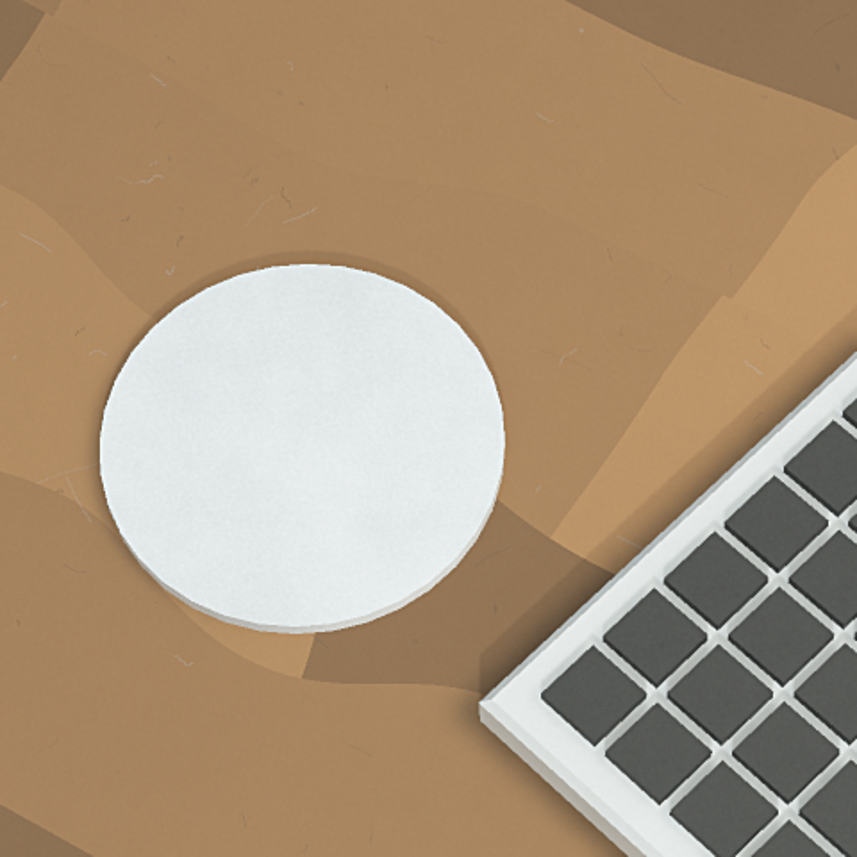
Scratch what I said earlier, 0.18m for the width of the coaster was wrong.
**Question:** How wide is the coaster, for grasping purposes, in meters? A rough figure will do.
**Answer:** 0.09m

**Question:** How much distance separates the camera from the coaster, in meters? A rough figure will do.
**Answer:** 0.83m

